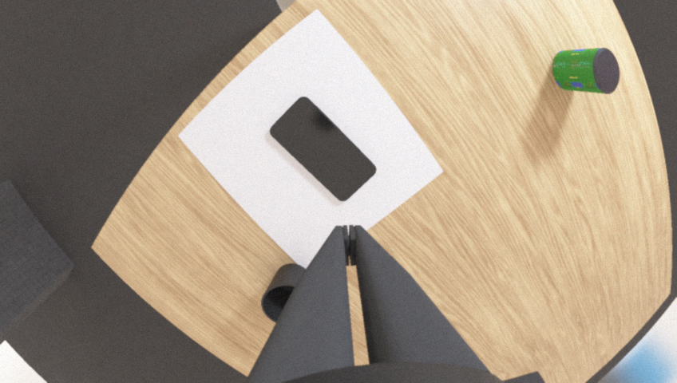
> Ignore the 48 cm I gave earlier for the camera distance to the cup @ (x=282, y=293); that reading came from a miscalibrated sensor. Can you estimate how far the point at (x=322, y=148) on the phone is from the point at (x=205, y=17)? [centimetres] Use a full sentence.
A straight line from the point at (x=322, y=148) on the phone to the point at (x=205, y=17) would be 117.2 cm long.
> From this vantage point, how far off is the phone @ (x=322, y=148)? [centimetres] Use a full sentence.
Seen from the camera, the phone @ (x=322, y=148) lies at a depth of 44.3 cm.
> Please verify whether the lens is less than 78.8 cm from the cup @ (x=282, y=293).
Yes
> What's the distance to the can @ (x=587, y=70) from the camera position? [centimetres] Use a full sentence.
In camera coordinates, the can @ (x=587, y=70) has a depth of 33.7 cm.
